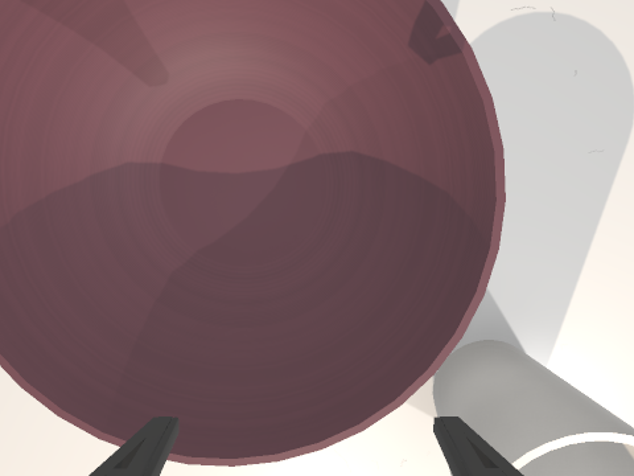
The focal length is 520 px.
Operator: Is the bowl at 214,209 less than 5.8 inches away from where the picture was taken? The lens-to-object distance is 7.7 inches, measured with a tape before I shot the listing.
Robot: no
